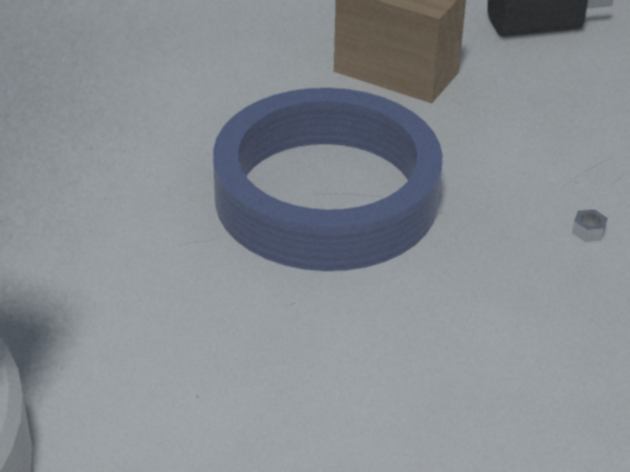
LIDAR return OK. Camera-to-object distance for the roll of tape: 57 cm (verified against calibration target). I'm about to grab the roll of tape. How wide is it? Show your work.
Distance ≈ 57.0 cm (from the question)
Edge pixels: (214, 179), (440, 179)
Size in the image = 440 - 214 = 226 px
Focal length ≈ 1360 px
Real size = distance * size in the image / focal length = 57.0 * 226 / 1360 = 9.5 cm
